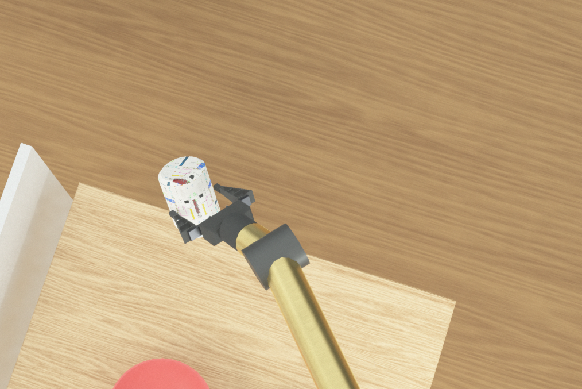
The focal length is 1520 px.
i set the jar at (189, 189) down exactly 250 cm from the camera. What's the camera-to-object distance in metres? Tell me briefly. 2.5 m, as you mentioned.
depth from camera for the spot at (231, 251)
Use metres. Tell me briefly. Depth: 2.77 m.
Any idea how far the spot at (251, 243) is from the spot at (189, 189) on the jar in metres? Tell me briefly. 0.19 m
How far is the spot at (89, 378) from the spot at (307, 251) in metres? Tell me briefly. It comes to 1.09 m.
